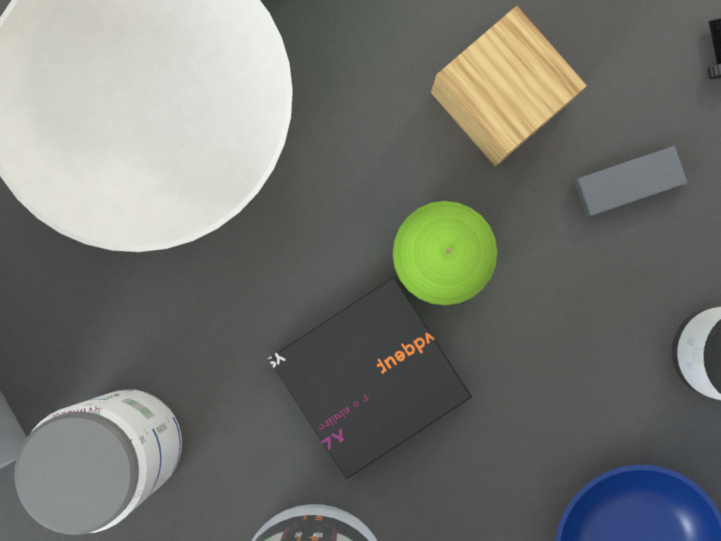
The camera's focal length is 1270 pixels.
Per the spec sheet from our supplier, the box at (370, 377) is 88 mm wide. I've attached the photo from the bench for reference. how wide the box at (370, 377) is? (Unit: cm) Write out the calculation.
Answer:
Physical size ≈ 8.8 cm (from the question)
So the width is 8.8 cm.
